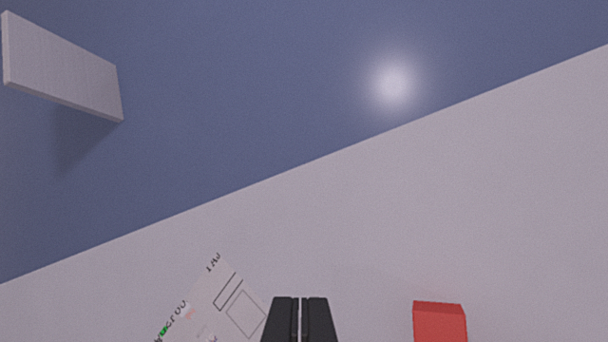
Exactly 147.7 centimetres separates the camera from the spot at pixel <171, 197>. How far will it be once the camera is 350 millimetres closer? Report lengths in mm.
1127
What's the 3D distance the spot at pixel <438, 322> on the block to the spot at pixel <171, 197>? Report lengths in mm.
1436
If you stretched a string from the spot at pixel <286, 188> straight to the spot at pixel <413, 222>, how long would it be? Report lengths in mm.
136
